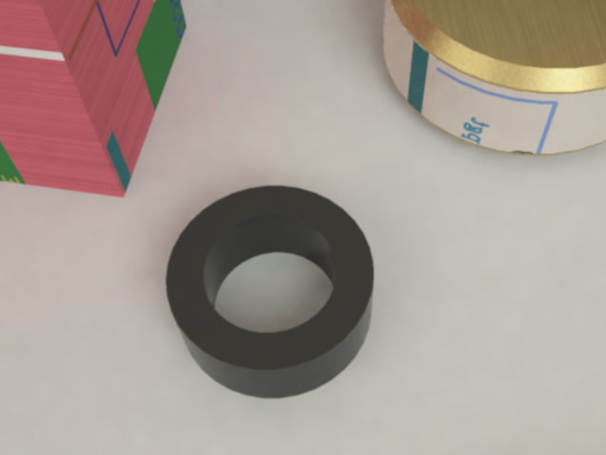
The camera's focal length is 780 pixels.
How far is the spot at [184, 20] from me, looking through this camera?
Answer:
Approx. 0.254 m
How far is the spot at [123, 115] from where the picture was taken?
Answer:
Approx. 0.214 m
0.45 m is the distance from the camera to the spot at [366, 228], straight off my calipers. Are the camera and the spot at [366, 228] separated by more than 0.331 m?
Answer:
Yep
